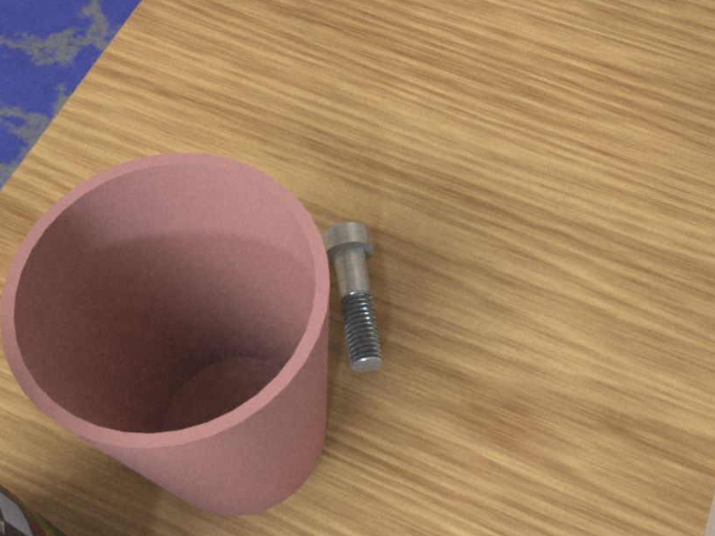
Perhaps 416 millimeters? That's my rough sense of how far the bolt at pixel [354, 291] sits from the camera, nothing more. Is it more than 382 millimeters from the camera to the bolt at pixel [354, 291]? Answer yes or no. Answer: No.
